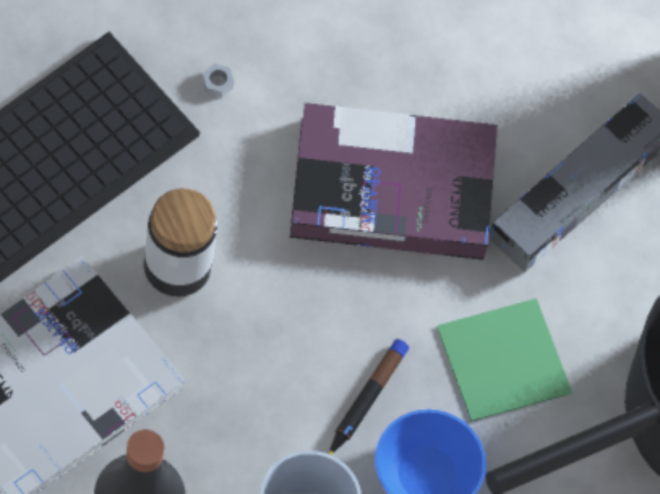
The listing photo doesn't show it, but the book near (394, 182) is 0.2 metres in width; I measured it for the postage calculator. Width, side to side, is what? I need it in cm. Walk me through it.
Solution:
Real size = 20.0 cm (as stated)
So the width is 20.0 cm.
